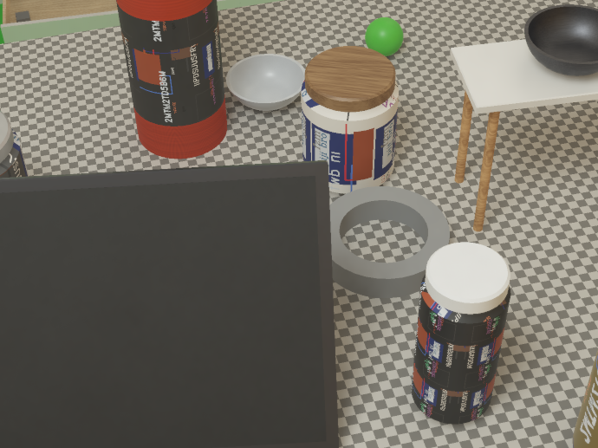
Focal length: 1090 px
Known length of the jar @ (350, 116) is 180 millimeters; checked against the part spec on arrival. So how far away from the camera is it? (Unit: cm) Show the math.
Real size = 18.0 cm (given)
Endpoints: (349, 46), (349, 191)
Size in the image = 191 − 46 = 145 px
Depth = focal length × real size ÷ size in the image = 1090 × 18.0 ÷ 145 = 135.3 cm
